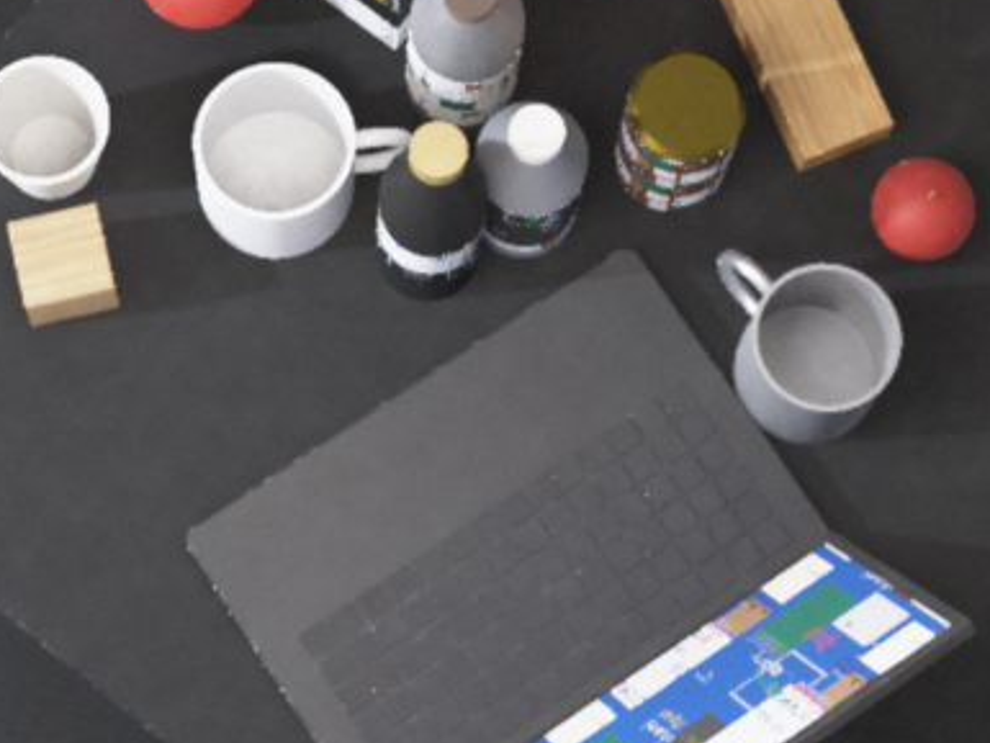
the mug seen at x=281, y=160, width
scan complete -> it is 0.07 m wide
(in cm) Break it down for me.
Physical span ~ 7.0 cm (your figure)
There's nothing to calculate: the width is 7.0 cm.
